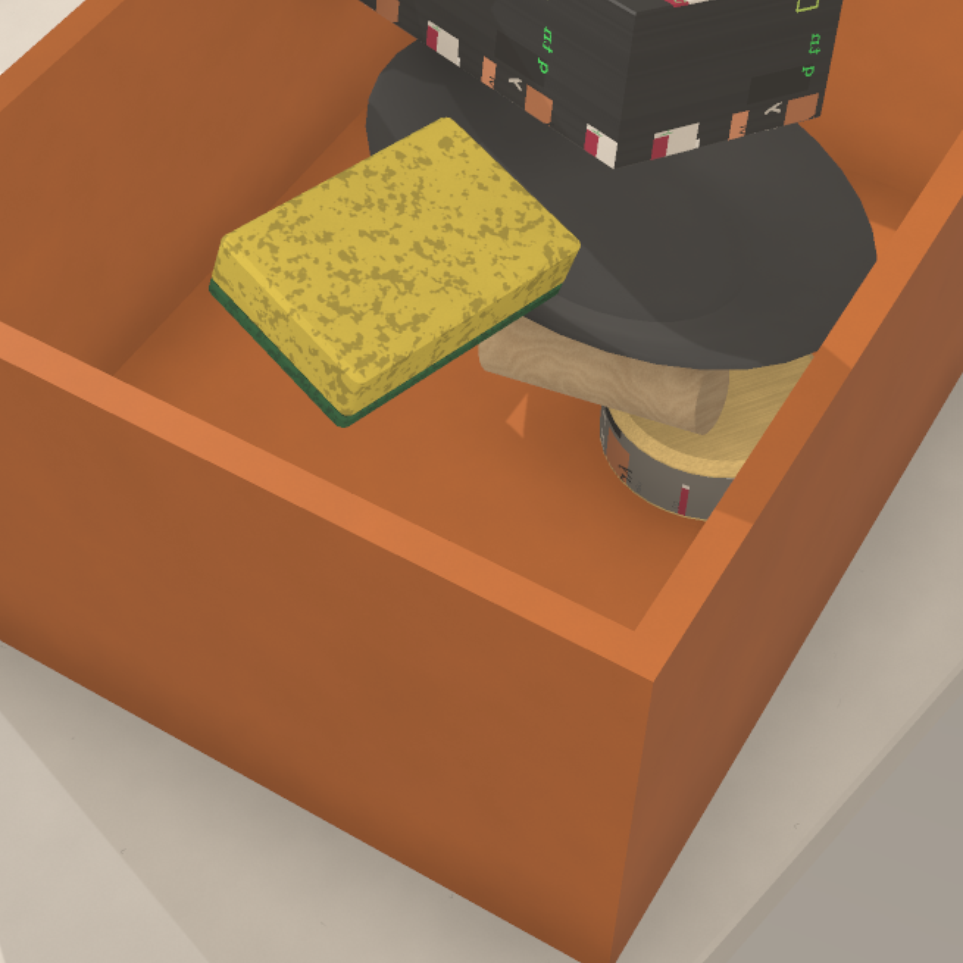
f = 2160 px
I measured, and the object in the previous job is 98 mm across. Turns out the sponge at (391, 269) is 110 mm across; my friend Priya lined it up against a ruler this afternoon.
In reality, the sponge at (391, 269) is 110 mm wide.
